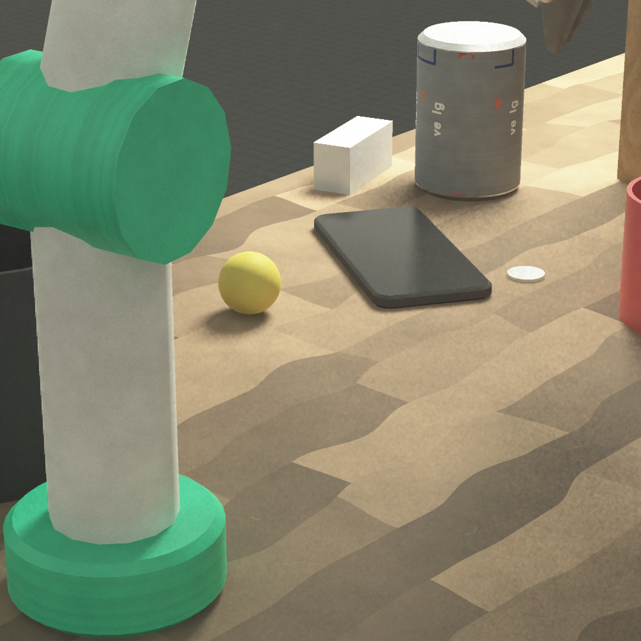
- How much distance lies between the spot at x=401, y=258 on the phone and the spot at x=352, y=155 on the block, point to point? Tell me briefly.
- Around 15.3 centimeters.
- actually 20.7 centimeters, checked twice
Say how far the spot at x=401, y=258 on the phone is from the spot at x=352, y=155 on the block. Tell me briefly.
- Straight line: 20.7 centimeters.
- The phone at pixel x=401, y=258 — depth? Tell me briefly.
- Depth: 152.9 centimeters.
